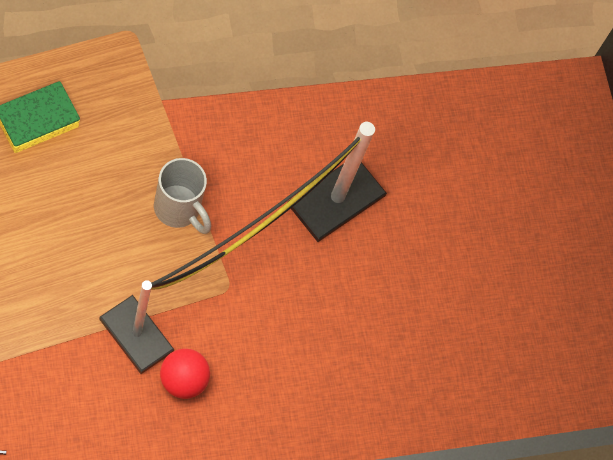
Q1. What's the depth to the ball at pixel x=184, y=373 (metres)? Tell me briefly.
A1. I'd estimate 2.36 m.

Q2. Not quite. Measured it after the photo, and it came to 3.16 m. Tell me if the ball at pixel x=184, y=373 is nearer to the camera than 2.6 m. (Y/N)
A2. N

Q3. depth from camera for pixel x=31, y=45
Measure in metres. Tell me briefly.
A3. Depth: 4.58 m.

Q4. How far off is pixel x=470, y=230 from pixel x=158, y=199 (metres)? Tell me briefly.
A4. 0.61 m

